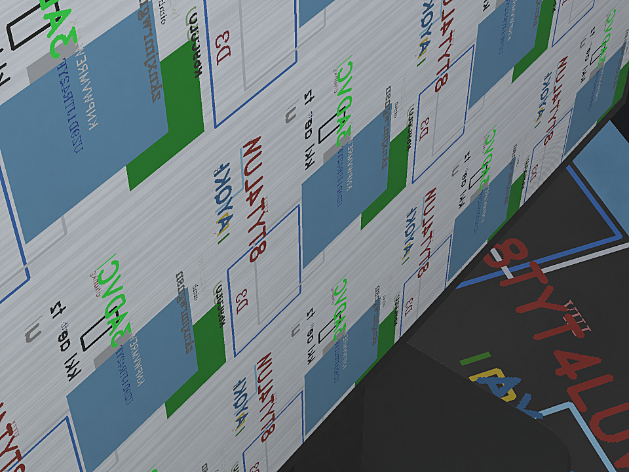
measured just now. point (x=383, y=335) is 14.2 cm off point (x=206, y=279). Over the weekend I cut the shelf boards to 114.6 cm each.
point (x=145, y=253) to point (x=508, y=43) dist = 17.7 cm.
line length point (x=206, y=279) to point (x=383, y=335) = 14.2 cm.
